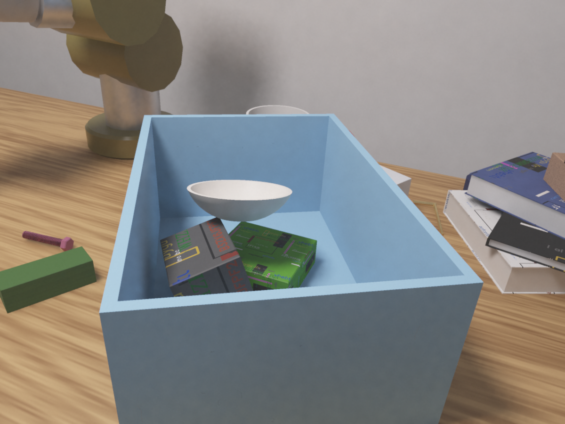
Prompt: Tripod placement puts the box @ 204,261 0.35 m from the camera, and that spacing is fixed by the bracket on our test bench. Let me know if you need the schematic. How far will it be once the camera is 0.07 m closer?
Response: 0.28 m

